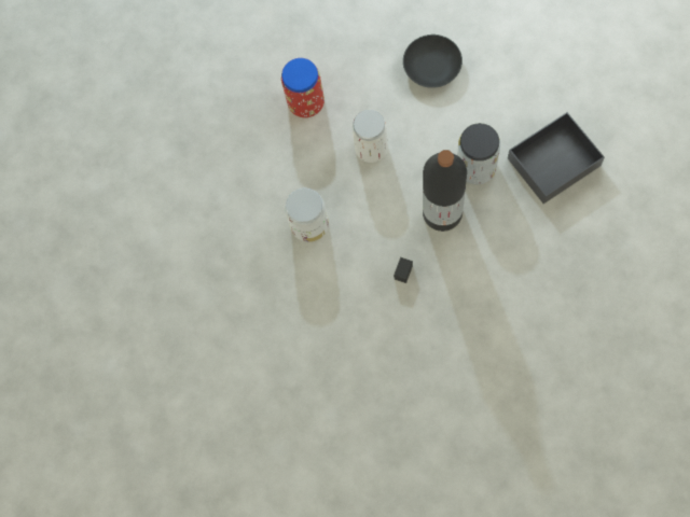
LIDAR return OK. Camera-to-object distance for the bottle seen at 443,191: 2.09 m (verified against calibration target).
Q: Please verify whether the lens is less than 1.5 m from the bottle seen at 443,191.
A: no
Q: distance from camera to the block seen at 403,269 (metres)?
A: 2.25 m
